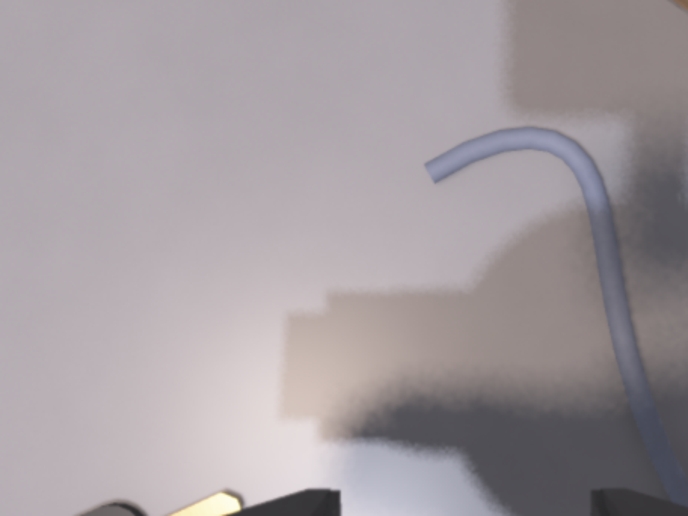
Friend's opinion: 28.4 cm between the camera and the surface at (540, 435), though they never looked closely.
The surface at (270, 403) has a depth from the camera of 19.8 cm.
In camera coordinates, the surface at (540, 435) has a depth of 18.4 cm.
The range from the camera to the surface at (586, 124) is 18.9 cm.
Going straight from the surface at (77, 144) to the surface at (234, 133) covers 4.3 cm.
